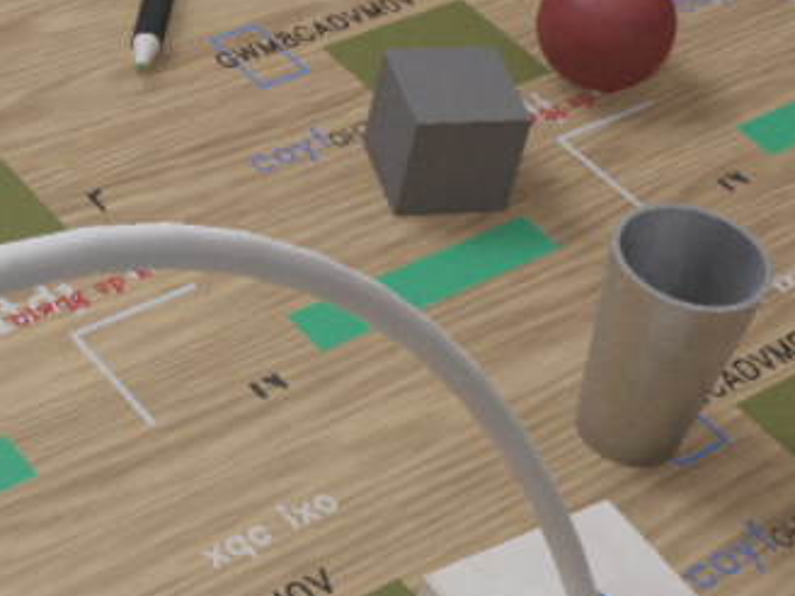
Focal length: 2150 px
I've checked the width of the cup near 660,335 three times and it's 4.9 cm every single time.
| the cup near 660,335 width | 4.9 cm |
